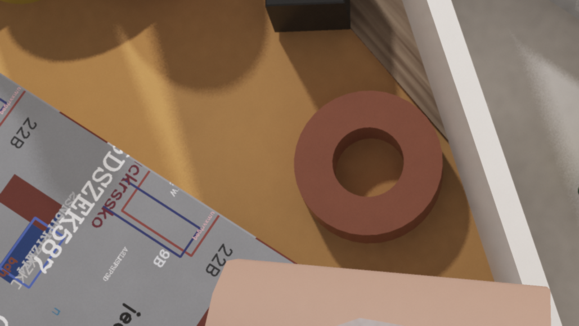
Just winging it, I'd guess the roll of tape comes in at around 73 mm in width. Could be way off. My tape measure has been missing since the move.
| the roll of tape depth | 626 mm |
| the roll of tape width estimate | 66 mm |
